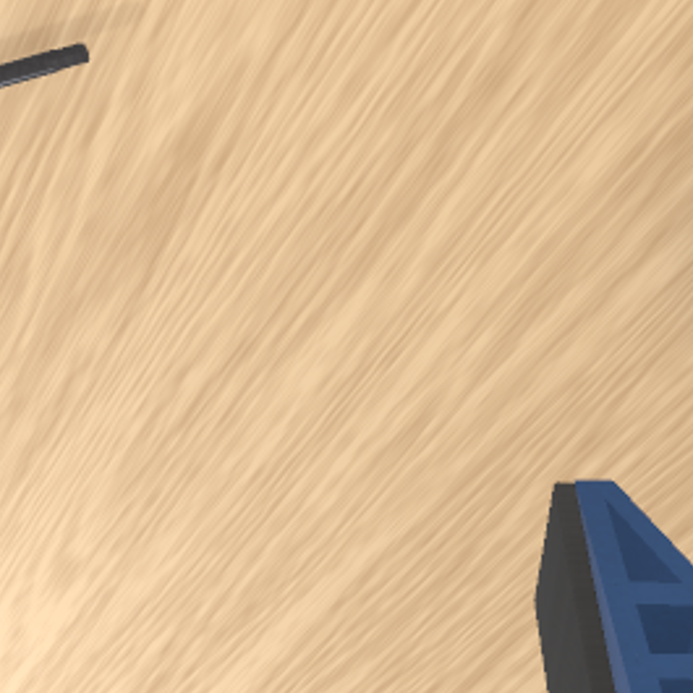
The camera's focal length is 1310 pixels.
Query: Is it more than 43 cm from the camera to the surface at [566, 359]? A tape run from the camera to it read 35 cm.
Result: No
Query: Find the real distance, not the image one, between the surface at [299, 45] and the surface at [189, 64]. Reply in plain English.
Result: The direct distance between the surface at [299, 45] and the surface at [189, 64] works out to 2.5 cm.
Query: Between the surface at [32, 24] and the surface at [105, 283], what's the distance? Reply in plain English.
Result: The surface at [32, 24] and the surface at [105, 283] are 7.4 cm apart.
